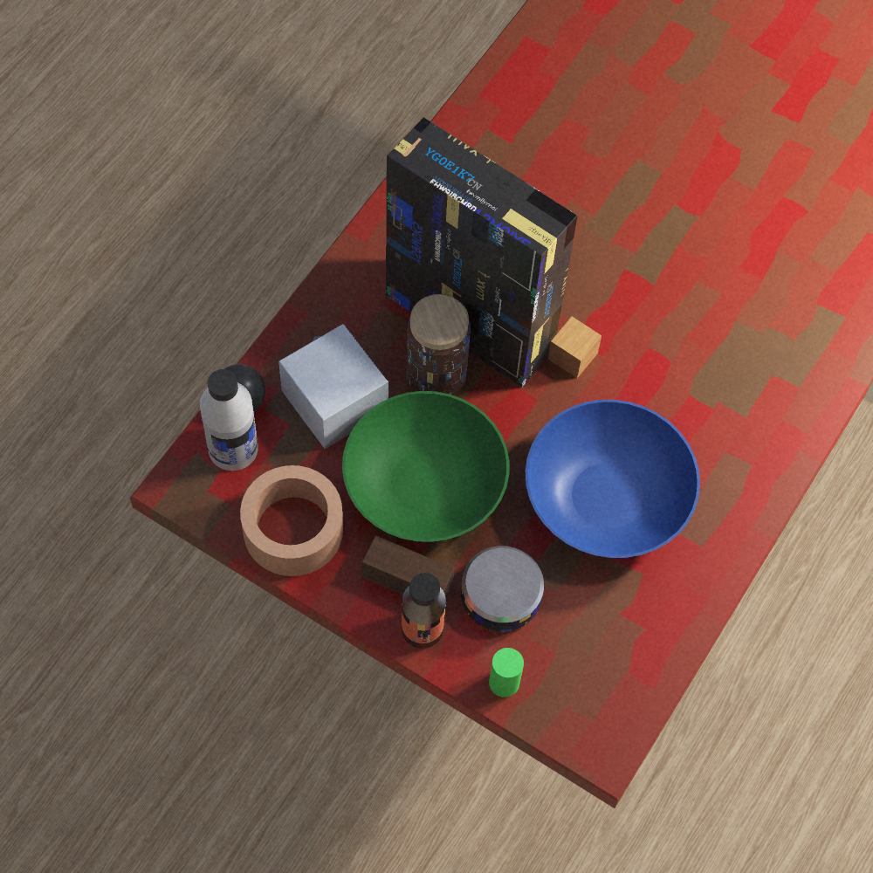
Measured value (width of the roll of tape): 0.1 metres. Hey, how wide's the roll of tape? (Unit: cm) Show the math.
True size ≈ 10.0 cm (from the question)
No estimate is needed, so the answer is 10.0 cm.
